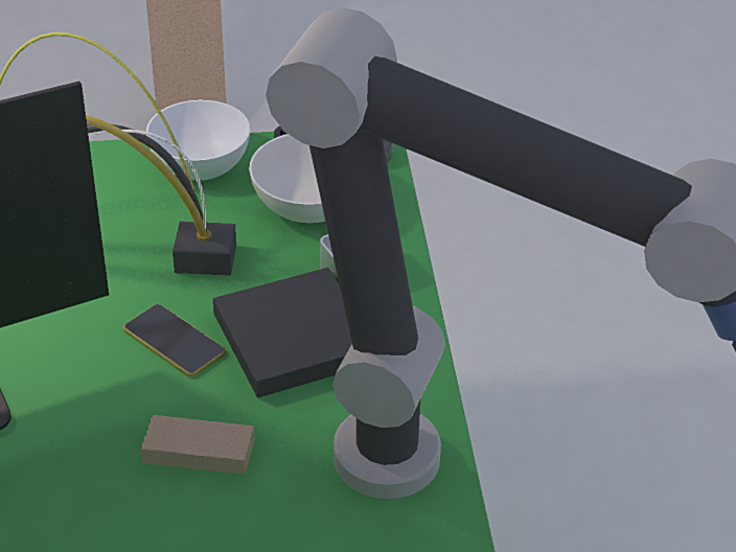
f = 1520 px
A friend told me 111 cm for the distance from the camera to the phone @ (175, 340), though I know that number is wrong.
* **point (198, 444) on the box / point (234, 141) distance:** 66 cm.
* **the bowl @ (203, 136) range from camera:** 247 cm.
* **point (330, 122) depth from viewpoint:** 158 cm.
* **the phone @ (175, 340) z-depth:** 212 cm.
